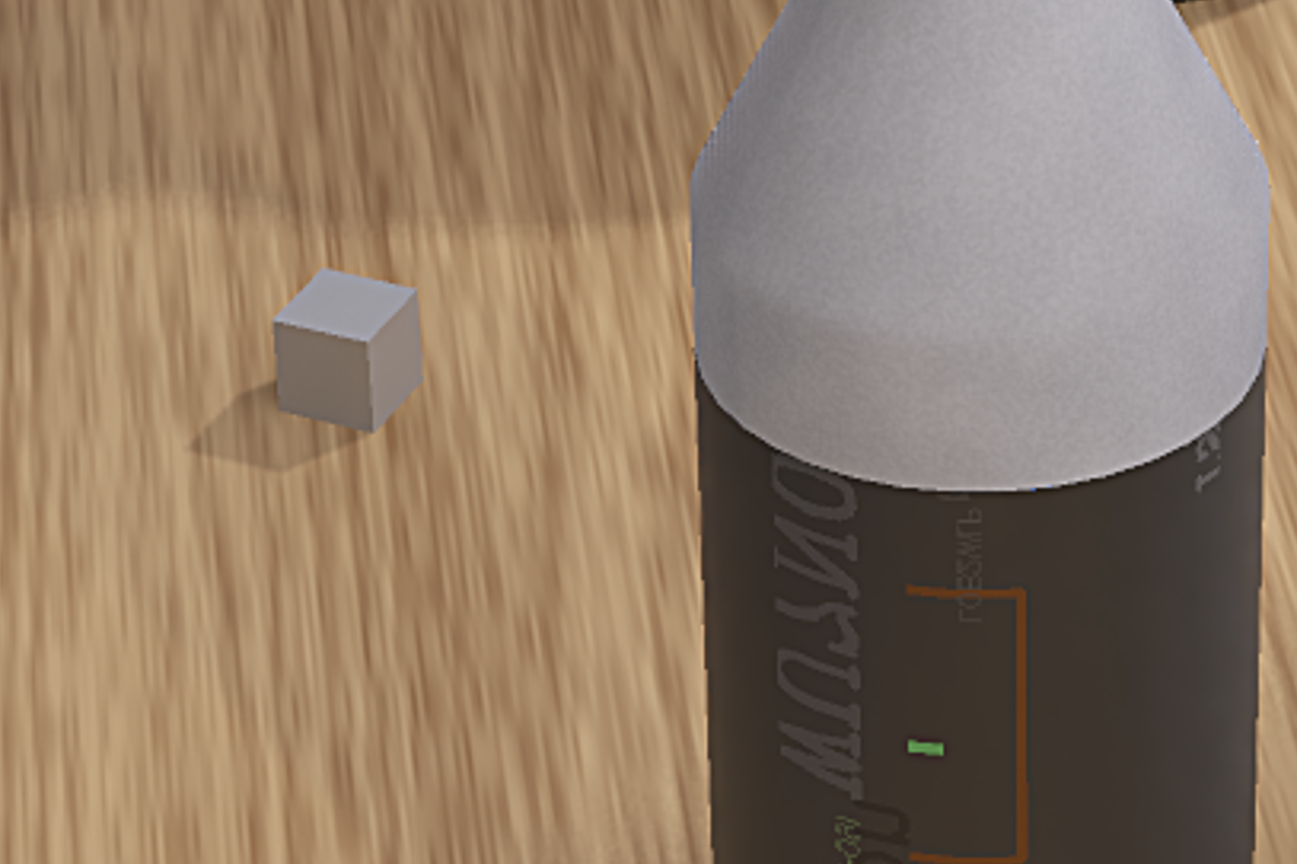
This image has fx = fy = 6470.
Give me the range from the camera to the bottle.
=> 76.9 centimetres
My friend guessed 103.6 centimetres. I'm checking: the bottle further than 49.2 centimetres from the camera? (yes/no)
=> Yes
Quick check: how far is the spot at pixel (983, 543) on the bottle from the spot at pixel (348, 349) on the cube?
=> 25.8 centimetres
